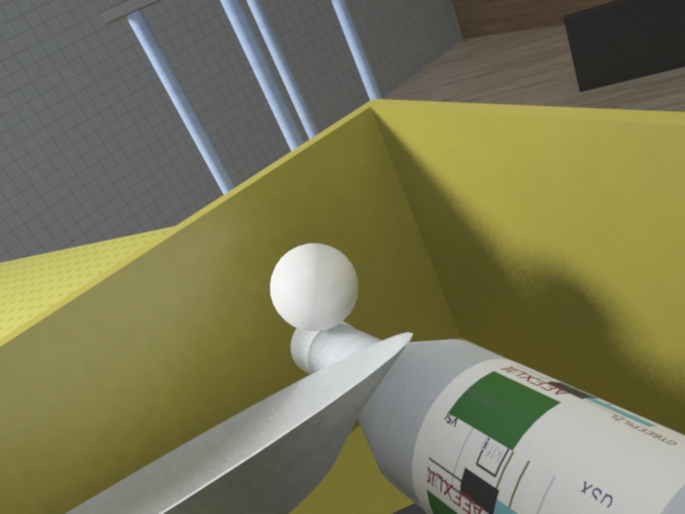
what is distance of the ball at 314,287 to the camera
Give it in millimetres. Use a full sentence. The camera is separated from the ball at 314,287 by 271 mm.
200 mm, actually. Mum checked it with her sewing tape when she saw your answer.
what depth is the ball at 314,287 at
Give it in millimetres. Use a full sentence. The distance from the camera to the ball at 314,287 is 200 mm.
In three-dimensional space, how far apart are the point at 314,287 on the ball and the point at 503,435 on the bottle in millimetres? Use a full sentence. Measured in 3D, the distance from the point at 314,287 on the ball to the point at 503,435 on the bottle is 84 mm.
